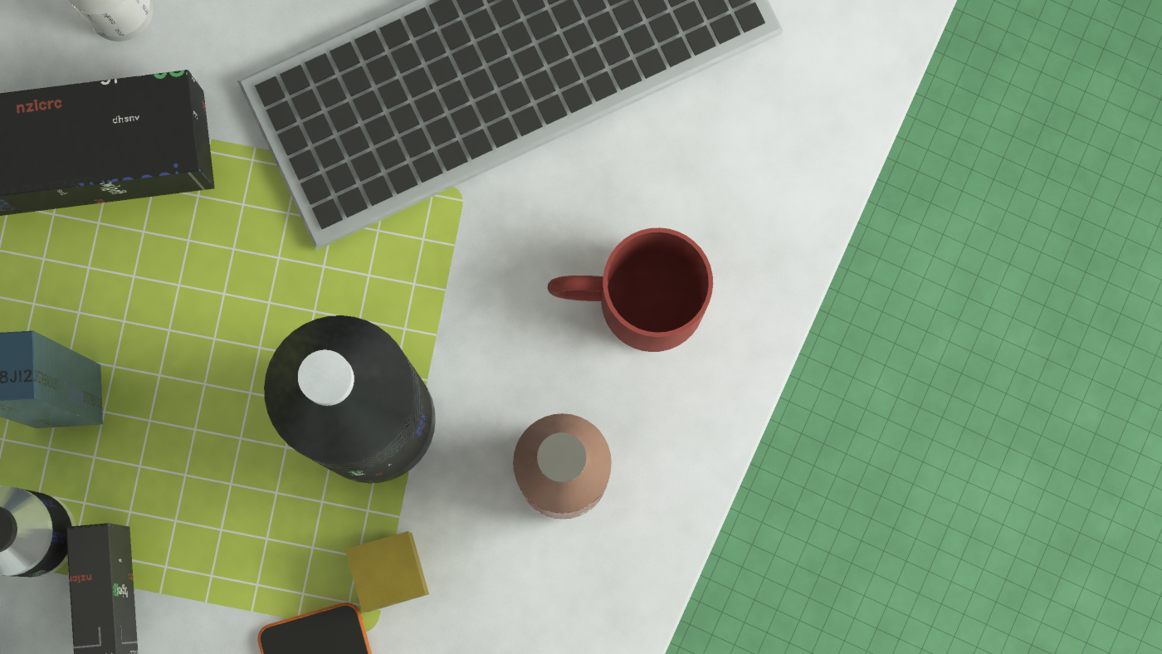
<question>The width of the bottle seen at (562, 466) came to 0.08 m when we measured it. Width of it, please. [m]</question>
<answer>0.08 m.</answer>
